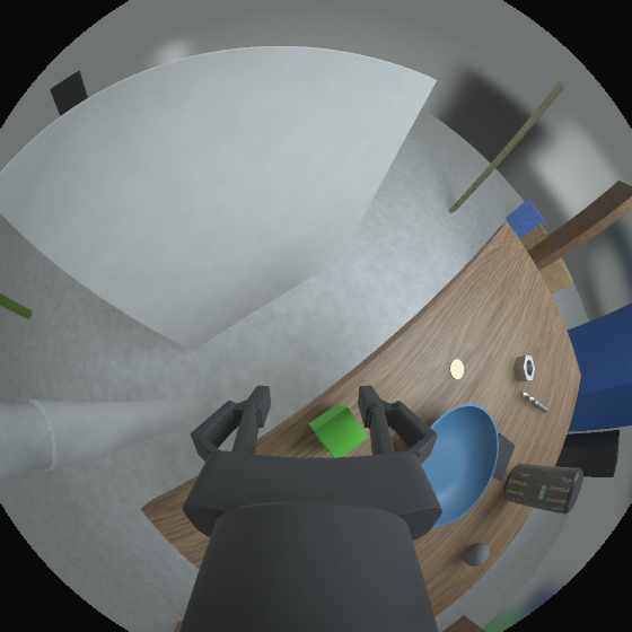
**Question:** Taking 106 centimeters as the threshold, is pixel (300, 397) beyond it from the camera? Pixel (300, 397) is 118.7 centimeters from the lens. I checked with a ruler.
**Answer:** yes

